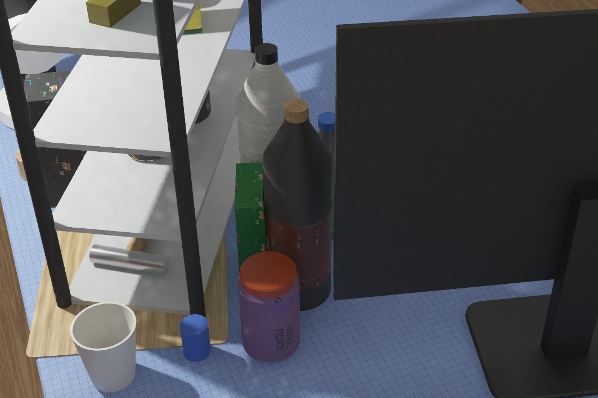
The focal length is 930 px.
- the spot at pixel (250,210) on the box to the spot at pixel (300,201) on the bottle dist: 7.5 cm
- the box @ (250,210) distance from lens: 119.3 cm
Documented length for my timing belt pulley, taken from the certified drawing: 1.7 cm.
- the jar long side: 14.4 cm
